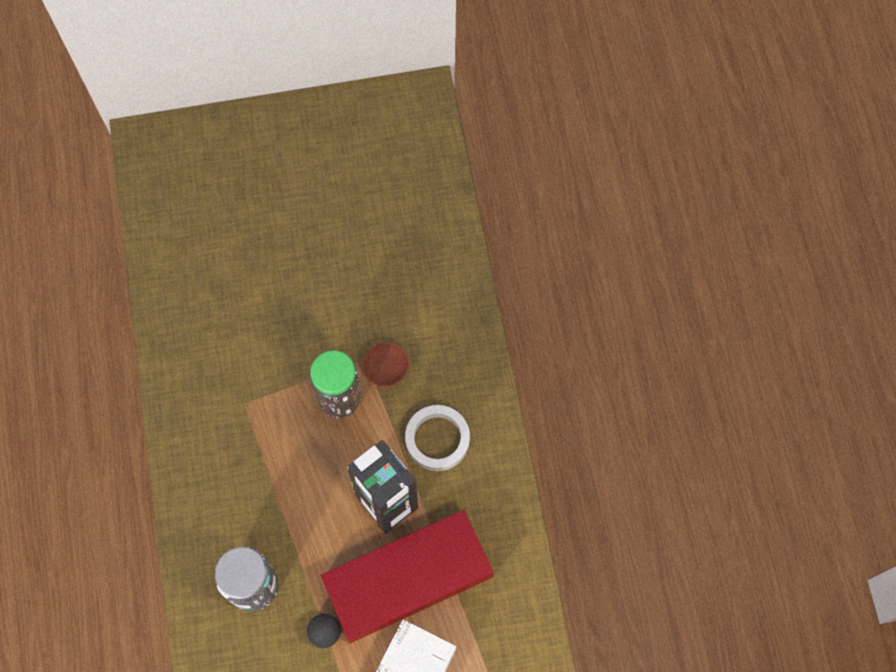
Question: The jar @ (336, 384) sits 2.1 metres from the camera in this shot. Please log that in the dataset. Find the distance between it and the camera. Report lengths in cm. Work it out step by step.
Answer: Distance = 210.0 cm (as stated)
No estimate is needed, so the answer is 210.0 cm.
